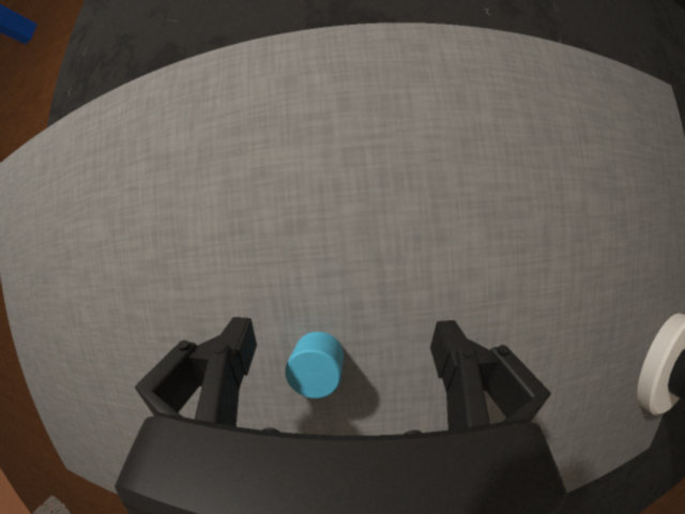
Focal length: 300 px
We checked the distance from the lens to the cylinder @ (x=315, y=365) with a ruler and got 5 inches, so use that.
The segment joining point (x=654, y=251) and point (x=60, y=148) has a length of 18.1 inches.
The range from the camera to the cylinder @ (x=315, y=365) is 5 inches.
